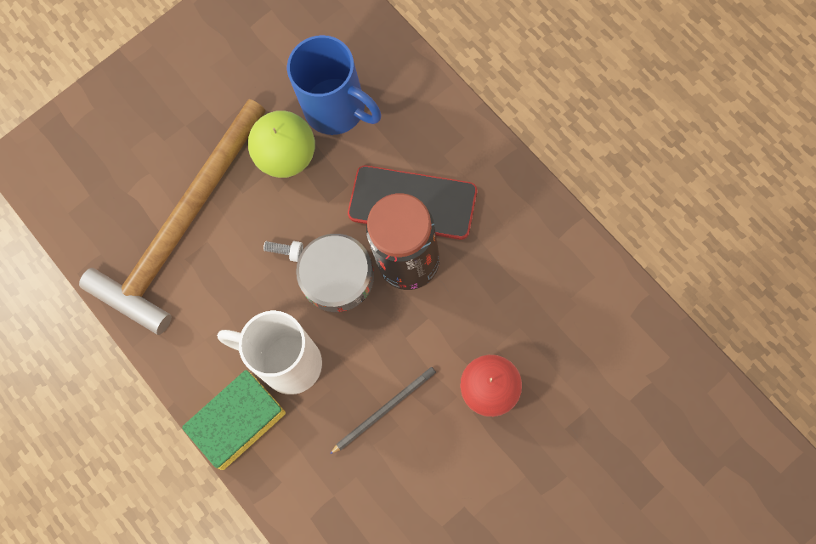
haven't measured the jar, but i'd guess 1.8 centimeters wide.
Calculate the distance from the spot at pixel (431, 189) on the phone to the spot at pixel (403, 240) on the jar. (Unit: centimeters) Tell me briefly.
It comes to 17 centimeters.
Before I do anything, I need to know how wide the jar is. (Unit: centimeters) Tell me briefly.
Around 6.7 centimeters, I'd say.
